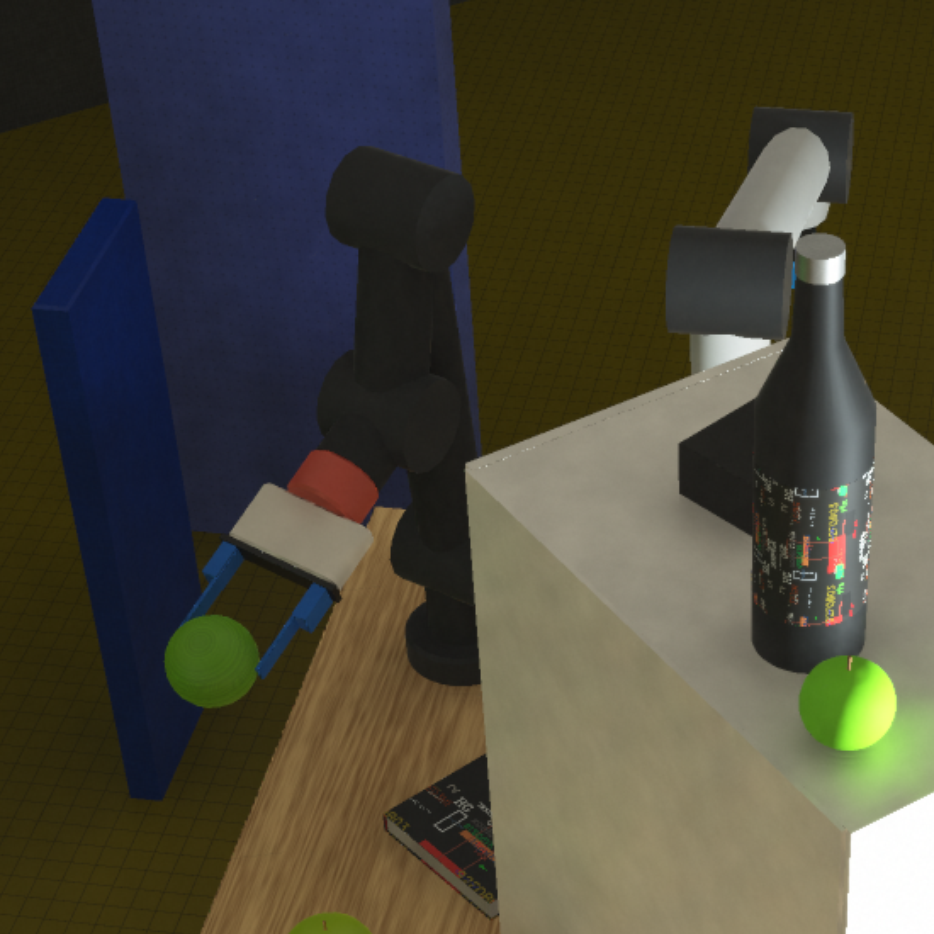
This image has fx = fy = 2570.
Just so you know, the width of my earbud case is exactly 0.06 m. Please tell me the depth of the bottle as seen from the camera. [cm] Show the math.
Real size ≈ 7.4 cm
Edges: (755, 451), (874, 454)
Size in the image = √((874 - 755)² + (454 - 451)²) = 119 px
Depth = focal length × real size / size in the image = 2570 × 7.4 / 119 = 159.8 cm
